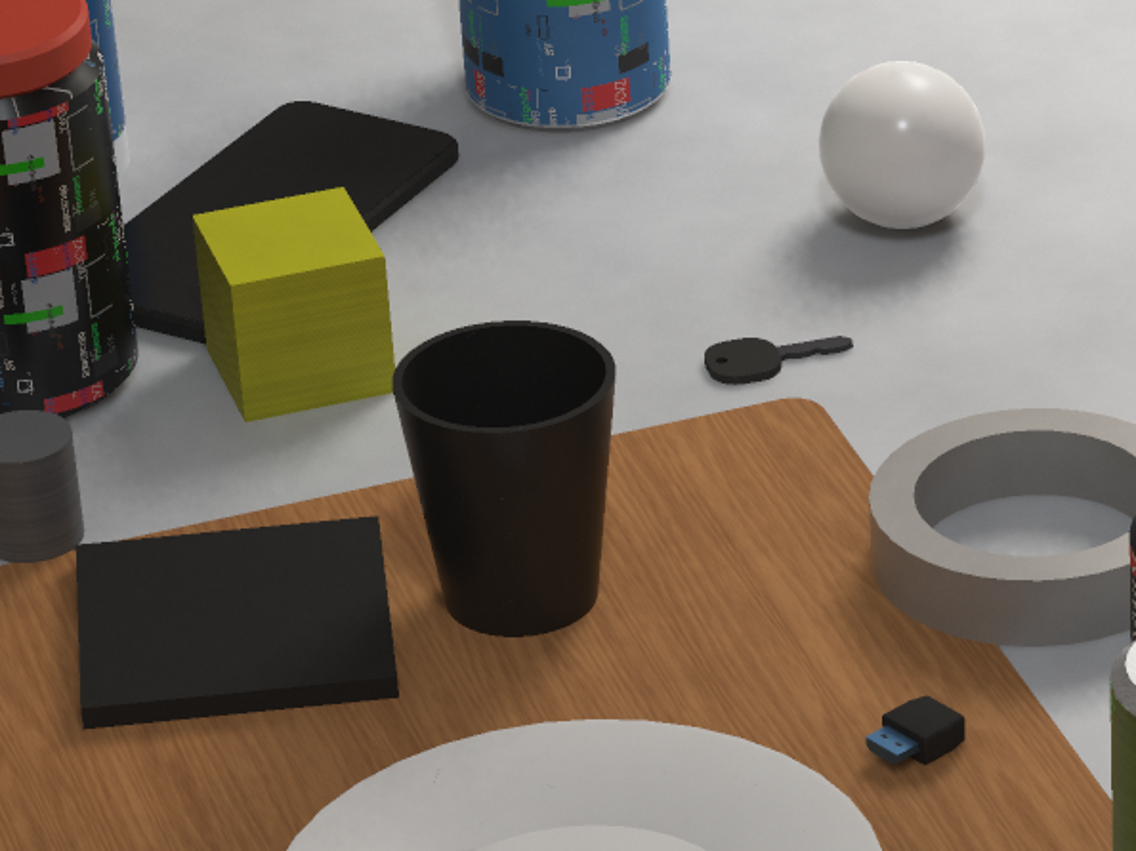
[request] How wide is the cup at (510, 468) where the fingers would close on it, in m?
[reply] 0.06 meters
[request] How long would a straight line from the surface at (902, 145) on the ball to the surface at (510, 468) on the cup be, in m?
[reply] 0.27 meters
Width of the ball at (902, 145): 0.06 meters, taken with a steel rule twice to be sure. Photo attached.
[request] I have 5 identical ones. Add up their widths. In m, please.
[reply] 0.3 meters
